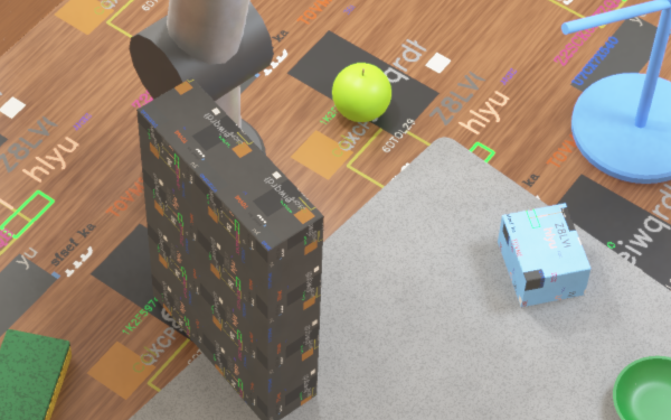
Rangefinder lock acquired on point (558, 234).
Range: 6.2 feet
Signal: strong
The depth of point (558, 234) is 6.2 feet.
